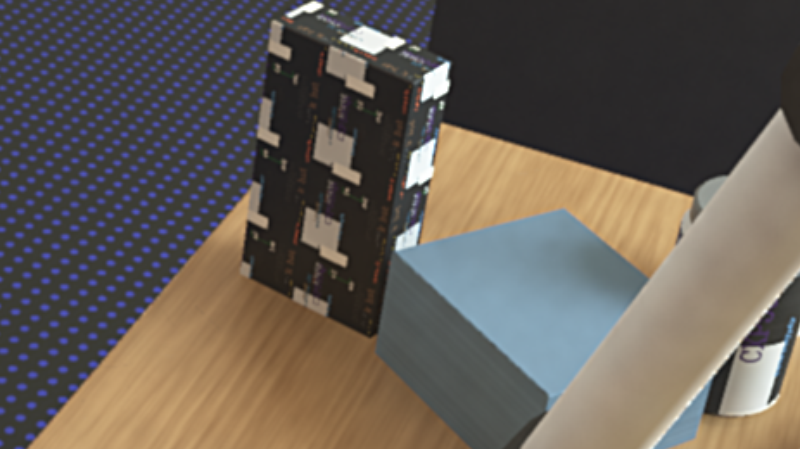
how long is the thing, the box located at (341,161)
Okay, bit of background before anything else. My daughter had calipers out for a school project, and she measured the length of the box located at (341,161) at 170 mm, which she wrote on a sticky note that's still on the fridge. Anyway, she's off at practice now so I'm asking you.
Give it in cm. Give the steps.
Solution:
True size = 17.0 cm (from the question)
There's nothing to calculate: the length is 17.0 cm.
